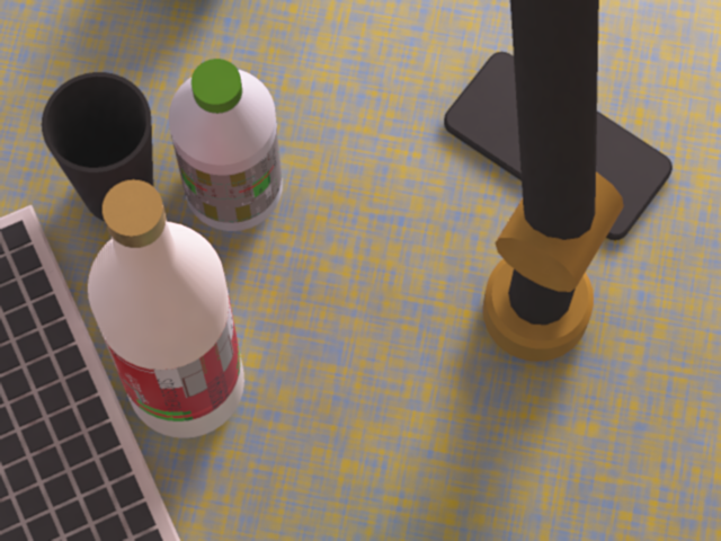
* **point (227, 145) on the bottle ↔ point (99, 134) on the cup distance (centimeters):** 13
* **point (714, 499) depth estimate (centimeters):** 118.3
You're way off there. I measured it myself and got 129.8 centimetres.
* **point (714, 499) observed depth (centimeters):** 129.8
